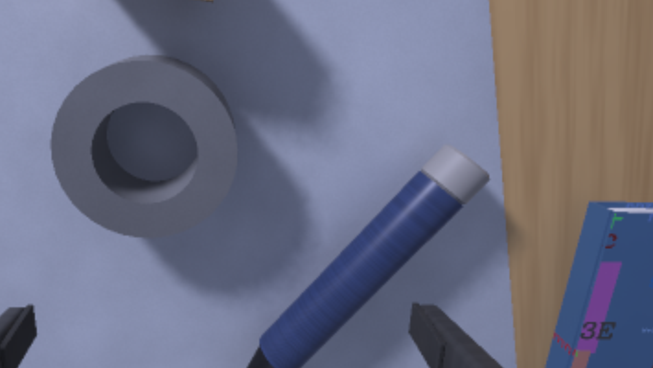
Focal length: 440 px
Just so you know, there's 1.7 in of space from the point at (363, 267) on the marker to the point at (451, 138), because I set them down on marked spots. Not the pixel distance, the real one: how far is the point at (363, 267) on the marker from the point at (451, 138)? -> From what you told me, 1.7 in.
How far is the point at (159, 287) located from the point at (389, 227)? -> It comes to 2.7 in.
